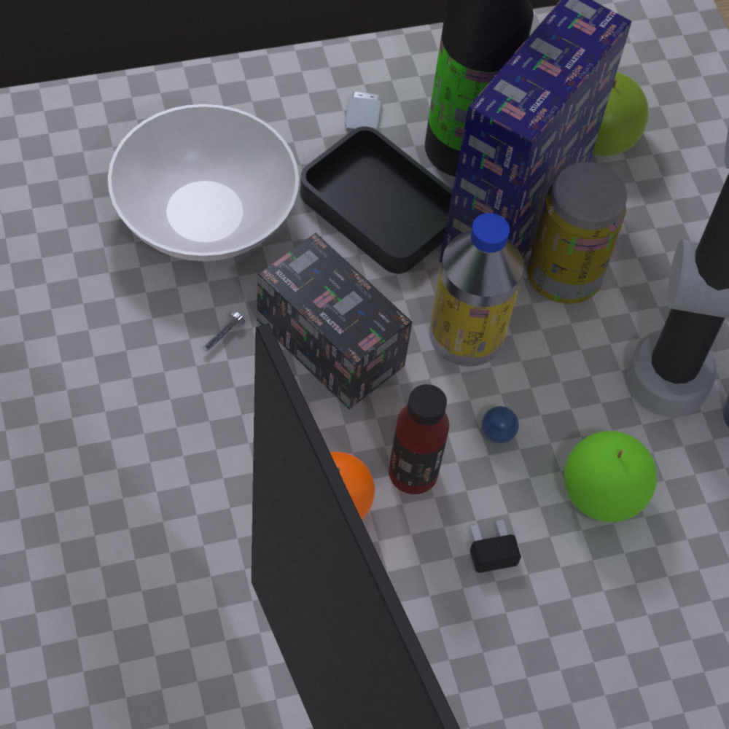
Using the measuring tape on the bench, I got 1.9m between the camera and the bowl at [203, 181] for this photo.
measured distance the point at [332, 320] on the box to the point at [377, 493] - 0.2m
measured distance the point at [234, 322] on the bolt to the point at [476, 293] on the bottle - 0.3m
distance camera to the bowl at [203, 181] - 1.9m
